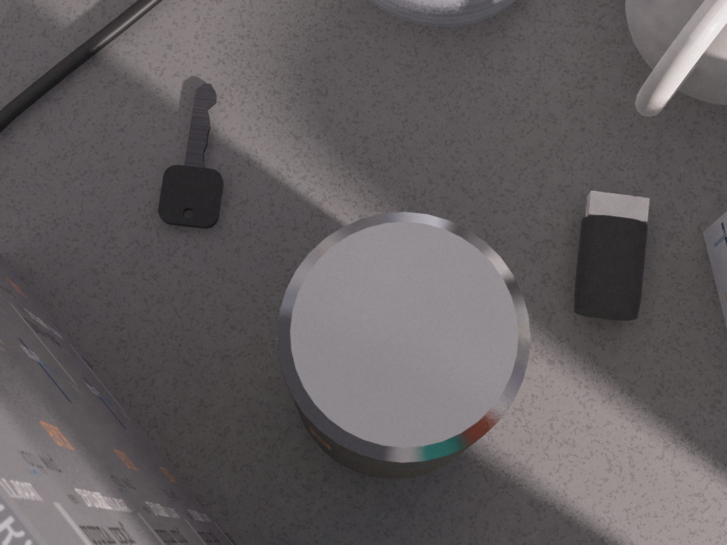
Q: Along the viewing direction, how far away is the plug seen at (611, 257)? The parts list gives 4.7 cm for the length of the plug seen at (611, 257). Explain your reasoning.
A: True span ≈ 4.7 cm (your figure)
Opposite edges: (605, 318), (617, 193)
Span in the image = sqrt((617 - 605)^2 + (318 - 193)^2) = 126 px
Focal length ≈ 1290 px
Depth = focal length * true span / span in the image = 1290 * 4.7 / 126 = 48.1 cm
